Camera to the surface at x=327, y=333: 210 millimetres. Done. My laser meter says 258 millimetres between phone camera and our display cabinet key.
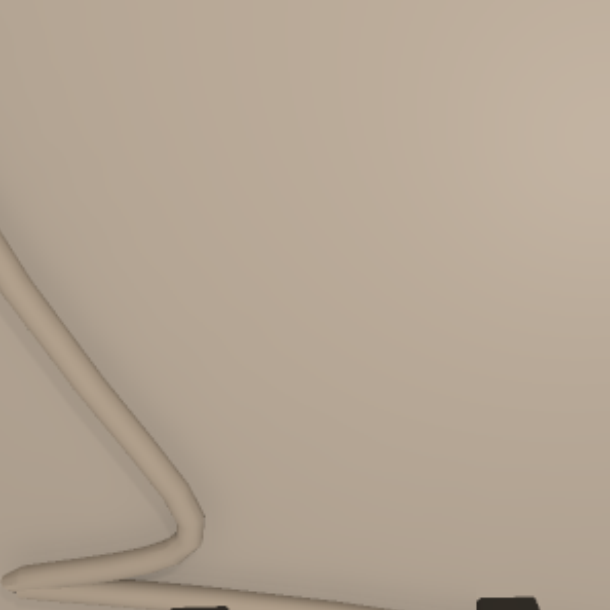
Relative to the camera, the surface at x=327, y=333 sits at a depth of 210 millimetres.
